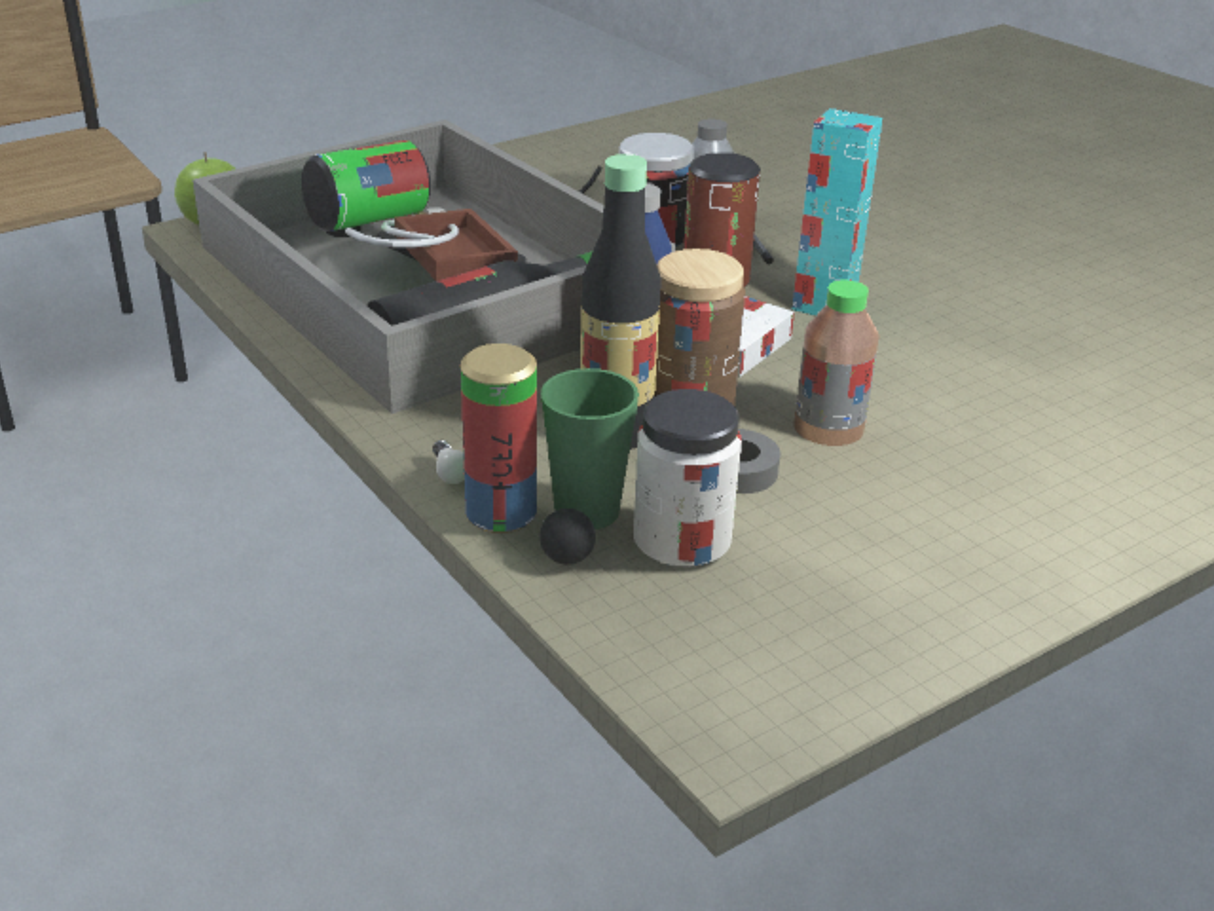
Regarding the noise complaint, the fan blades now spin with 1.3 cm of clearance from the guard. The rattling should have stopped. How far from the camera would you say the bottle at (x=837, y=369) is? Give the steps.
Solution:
Physical size ~ 13.3 cm
Endpoints: (828, 445), (848, 281)
Size in the image = sqrt((848 - 828)**2 + (445 - 281)**2) = 165 px
Focal length ~ 1350 px
Depth = focal length * physical size / size in the image = 1350 * 13.3 / 165 = 108.8 cm
